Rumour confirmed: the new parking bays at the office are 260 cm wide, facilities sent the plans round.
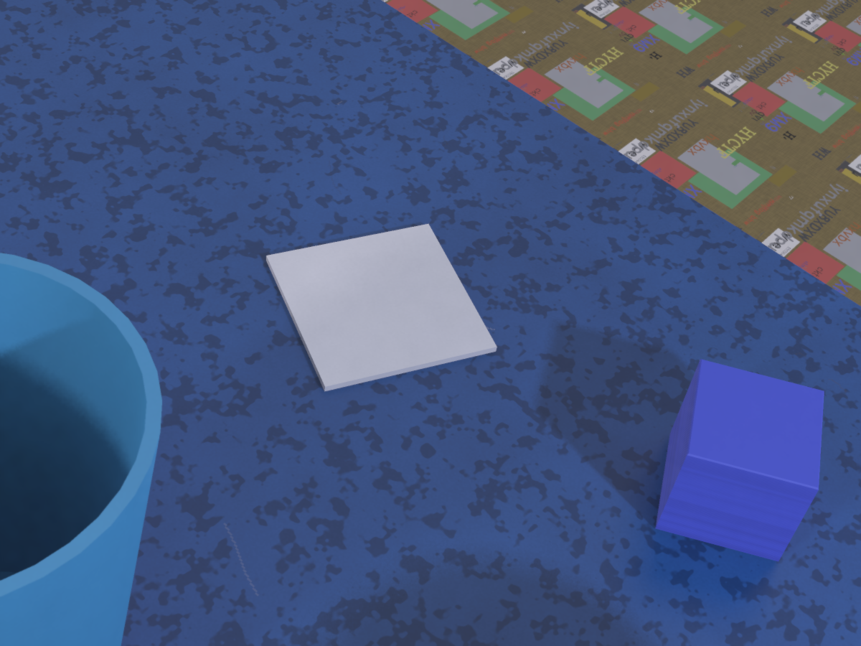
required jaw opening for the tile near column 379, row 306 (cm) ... 6
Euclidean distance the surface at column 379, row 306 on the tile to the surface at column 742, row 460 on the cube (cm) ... 13
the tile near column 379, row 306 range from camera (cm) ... 44
